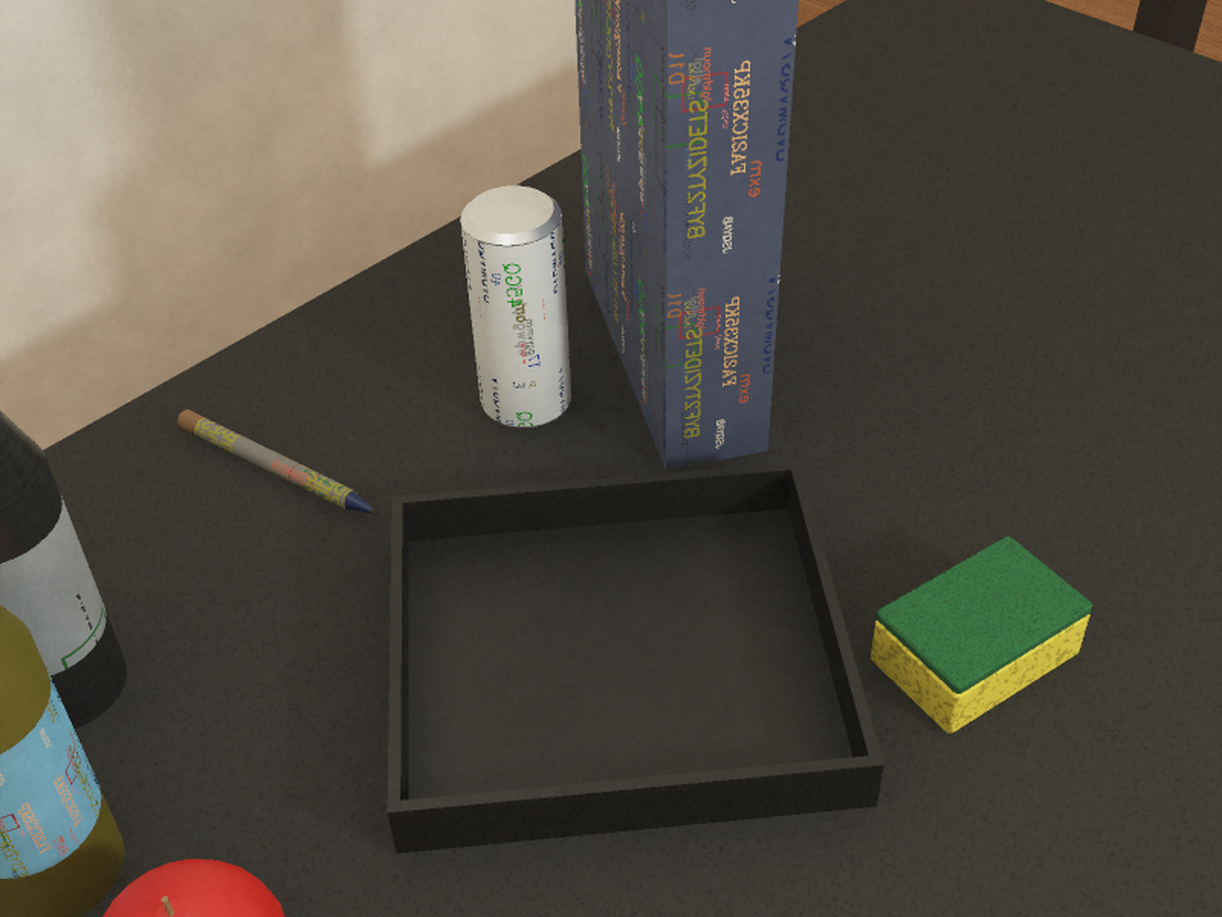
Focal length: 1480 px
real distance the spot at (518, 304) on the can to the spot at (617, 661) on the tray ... 19.8 cm
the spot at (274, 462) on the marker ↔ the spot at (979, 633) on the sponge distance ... 38.9 cm
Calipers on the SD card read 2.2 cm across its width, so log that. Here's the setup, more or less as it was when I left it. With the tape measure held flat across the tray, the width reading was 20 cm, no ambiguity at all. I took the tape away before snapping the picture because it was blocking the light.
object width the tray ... 20 cm
